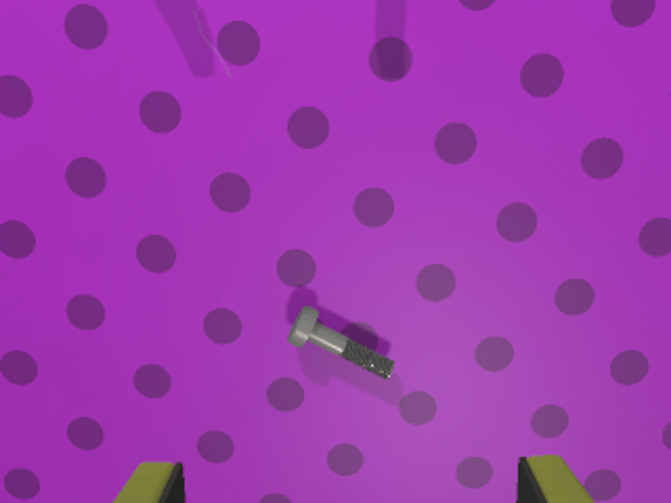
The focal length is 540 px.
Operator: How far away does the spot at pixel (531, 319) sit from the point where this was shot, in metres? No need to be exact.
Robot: 0.21 m
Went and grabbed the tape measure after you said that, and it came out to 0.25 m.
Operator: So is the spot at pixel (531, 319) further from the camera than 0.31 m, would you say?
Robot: no
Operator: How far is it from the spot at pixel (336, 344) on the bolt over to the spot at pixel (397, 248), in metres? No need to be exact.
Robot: 0.05 m
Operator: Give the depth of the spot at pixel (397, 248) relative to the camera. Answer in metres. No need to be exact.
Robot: 0.24 m
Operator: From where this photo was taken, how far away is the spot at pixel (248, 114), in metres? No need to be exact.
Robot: 0.23 m
